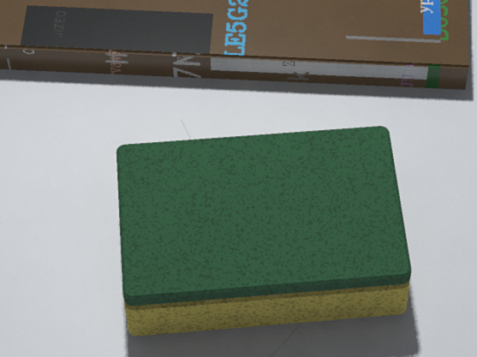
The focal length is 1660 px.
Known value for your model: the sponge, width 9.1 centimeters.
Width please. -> 9.1 centimeters.
